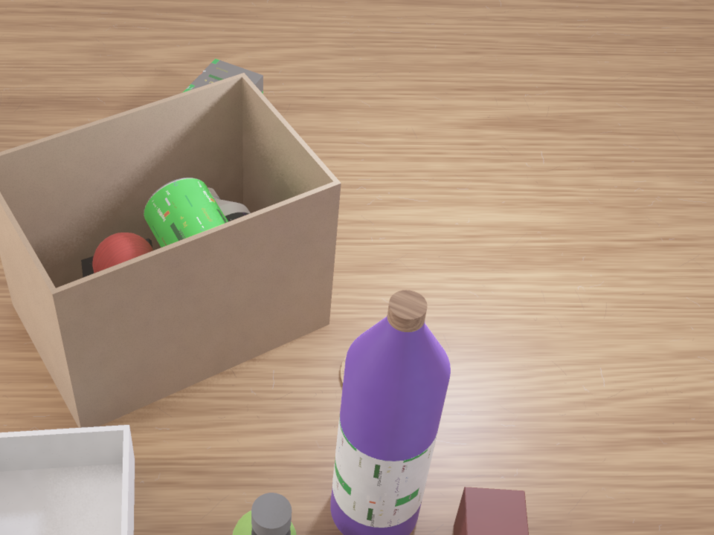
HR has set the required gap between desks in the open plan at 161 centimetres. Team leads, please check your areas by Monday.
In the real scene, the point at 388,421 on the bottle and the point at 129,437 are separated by 29 centimetres, point to point.
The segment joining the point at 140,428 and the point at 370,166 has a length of 49 centimetres.
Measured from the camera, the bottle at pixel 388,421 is 87 centimetres away.
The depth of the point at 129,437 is 102 centimetres.
